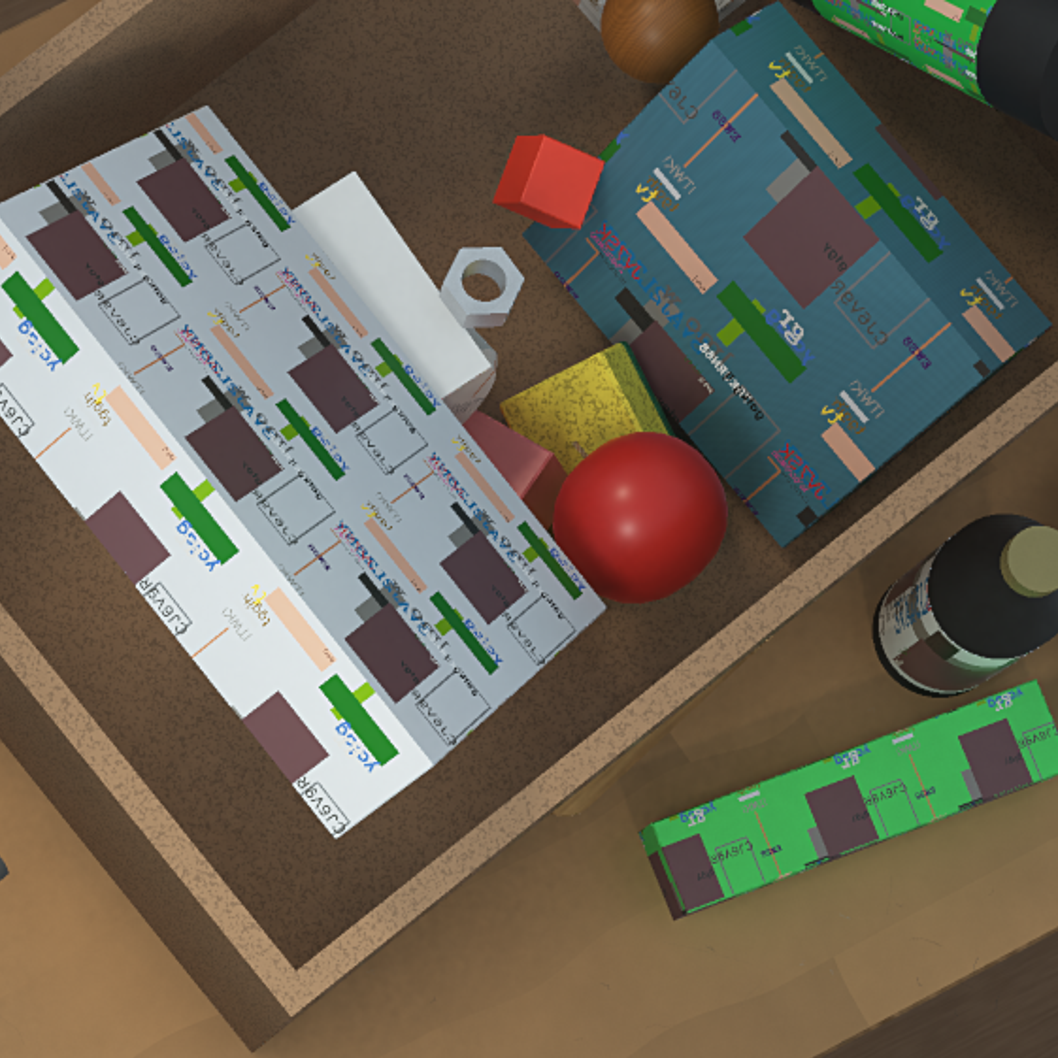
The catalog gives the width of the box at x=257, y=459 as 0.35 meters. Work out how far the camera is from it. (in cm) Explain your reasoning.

Physical size ~ 35.0 cm (your figure)
Edge pixels: (43, 183), (474, 727)
Size in the image = sqrt((474 - 43)**2 + (727 - 183)**2) = 694 px
Focal length ~ 4060 px
Distance = focal length * physical size / size in the image = 4060 * 35.0 / 694 = 204.8 cm
